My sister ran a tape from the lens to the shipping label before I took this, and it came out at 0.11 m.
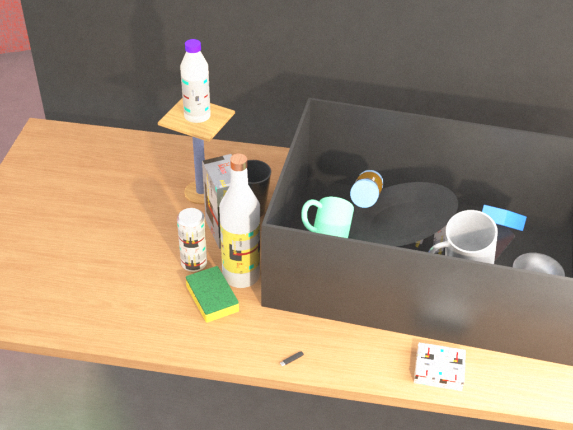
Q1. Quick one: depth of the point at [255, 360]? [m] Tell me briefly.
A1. Somewhere near 1.58 m.

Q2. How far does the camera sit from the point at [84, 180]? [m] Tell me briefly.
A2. It's about 1.94 m away.

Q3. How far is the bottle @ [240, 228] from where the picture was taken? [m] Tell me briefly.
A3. I'd estimate 1.6 m.

